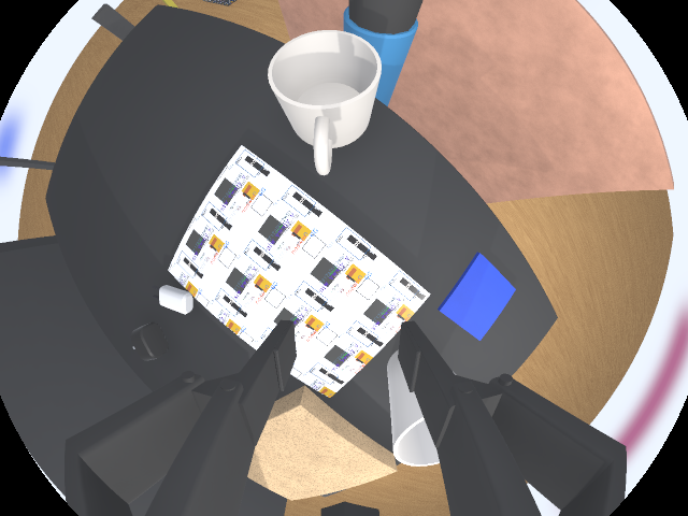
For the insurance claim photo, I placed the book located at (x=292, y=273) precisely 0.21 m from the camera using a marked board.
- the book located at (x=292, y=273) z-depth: 0.21 m
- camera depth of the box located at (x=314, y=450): 0.215 m
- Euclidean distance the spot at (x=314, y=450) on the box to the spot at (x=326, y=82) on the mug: 0.421 m
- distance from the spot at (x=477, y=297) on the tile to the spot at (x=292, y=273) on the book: 0.194 m
